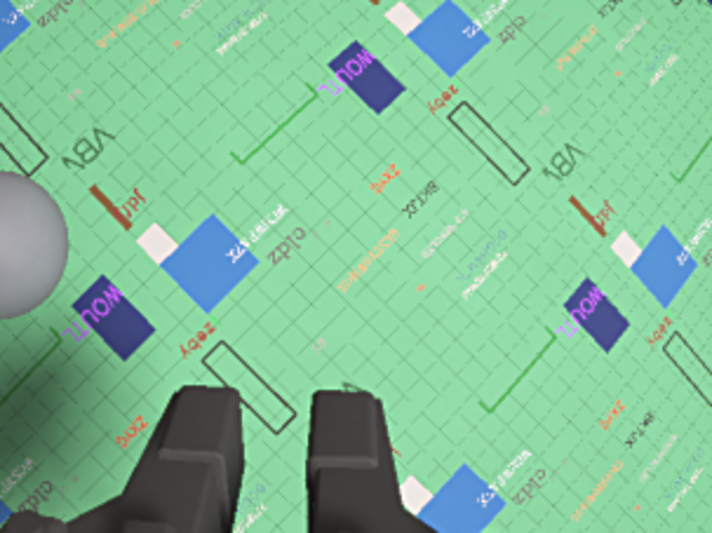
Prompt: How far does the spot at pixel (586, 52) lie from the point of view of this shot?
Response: 331 mm

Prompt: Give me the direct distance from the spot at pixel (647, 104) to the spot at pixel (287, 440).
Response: 236 mm

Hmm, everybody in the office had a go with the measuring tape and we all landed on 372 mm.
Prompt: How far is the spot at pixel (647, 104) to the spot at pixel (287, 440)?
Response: 372 mm

